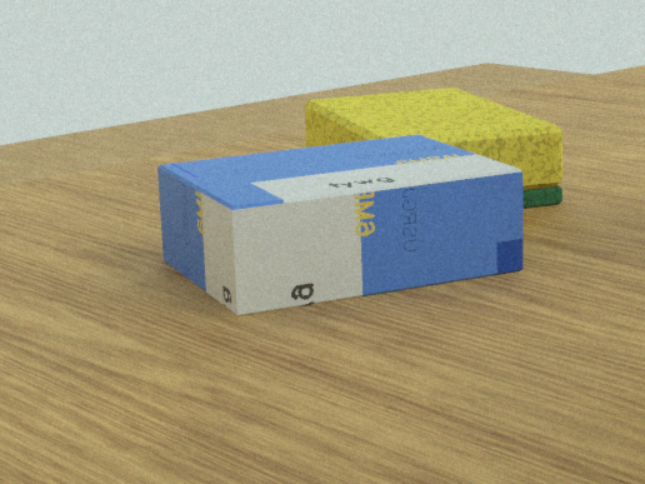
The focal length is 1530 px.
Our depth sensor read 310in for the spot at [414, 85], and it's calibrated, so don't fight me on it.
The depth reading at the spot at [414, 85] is 310in.
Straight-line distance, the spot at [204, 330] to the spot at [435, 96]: 10.1in.
